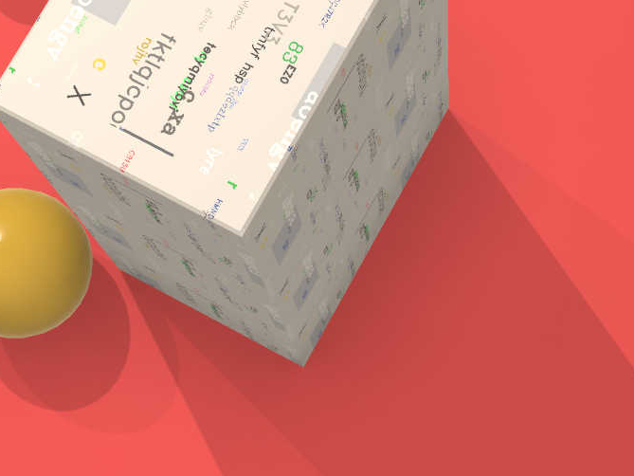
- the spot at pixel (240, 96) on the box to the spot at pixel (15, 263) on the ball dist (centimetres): 13.8
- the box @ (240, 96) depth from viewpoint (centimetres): 38.1
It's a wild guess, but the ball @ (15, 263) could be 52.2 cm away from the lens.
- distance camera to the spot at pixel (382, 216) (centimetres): 52.6
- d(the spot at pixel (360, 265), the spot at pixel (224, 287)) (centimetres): 8.2
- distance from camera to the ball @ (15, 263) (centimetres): 49.7
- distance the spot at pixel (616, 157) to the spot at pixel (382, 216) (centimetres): 7.3
